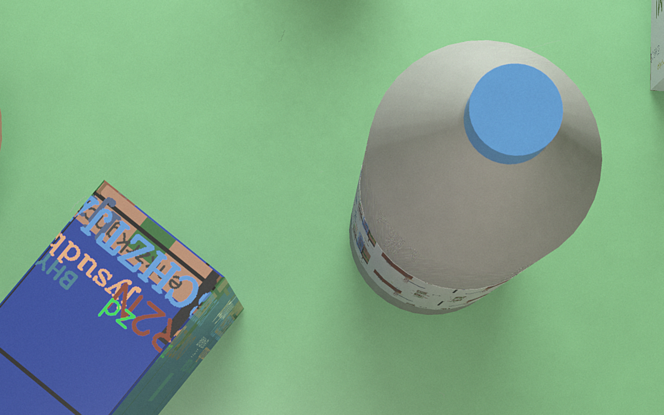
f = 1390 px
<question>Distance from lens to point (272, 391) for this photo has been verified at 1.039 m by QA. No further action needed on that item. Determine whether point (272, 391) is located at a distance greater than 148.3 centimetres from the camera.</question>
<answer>No</answer>
